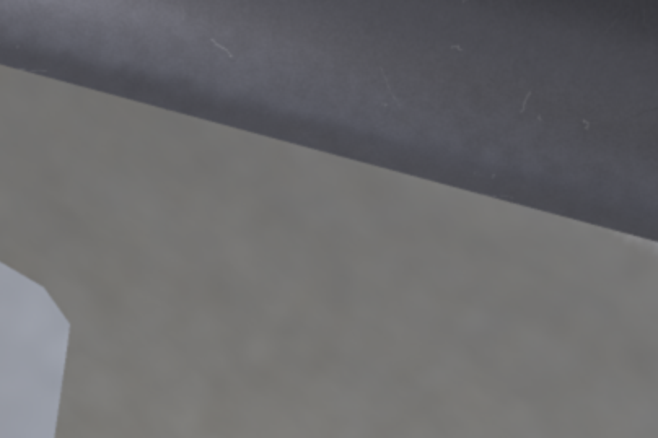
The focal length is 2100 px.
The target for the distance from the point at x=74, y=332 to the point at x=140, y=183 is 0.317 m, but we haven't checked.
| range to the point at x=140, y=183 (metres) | 1.37 |
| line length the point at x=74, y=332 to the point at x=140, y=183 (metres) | 0.288 |
